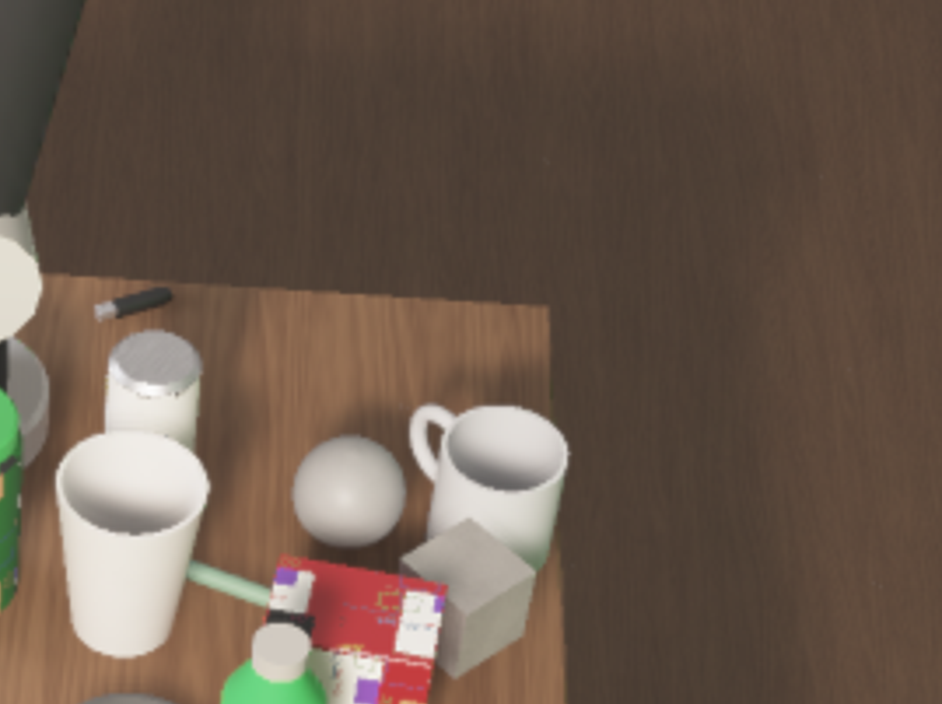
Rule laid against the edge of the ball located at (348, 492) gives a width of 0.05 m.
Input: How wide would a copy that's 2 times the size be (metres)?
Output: Going by the figure you gave, it's 0.1 m.
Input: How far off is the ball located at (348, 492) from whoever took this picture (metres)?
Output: It's 1.53 m away.
